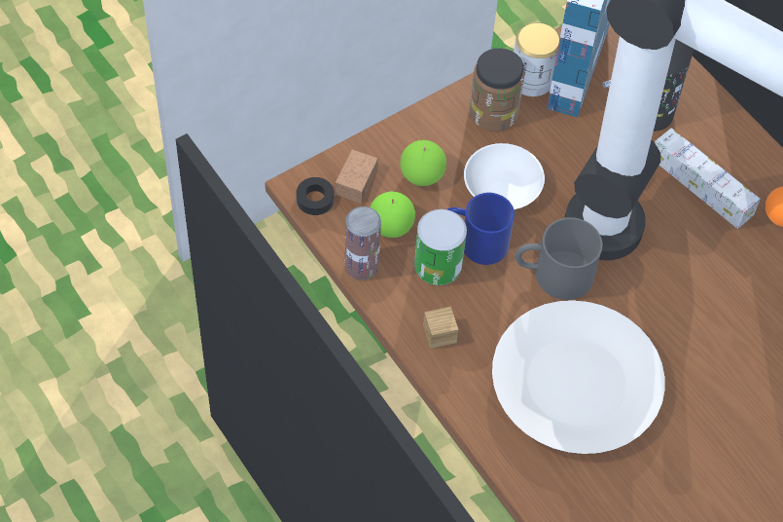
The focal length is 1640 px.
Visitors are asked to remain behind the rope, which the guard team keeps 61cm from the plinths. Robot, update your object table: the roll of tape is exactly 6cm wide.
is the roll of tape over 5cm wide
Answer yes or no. Yes.
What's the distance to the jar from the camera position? ~266cm.
